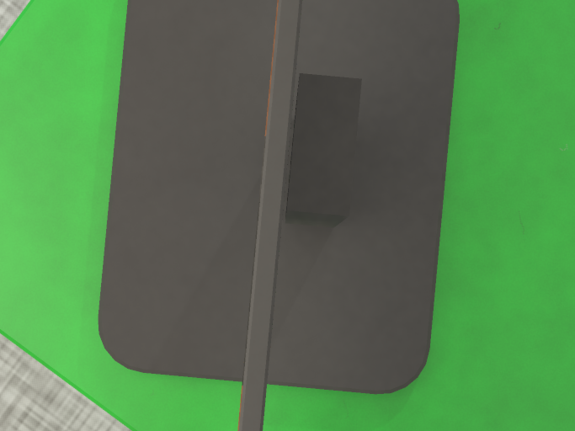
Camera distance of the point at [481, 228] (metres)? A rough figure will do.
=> 1.2
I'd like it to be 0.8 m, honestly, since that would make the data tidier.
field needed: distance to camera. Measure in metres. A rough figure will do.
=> 1.2
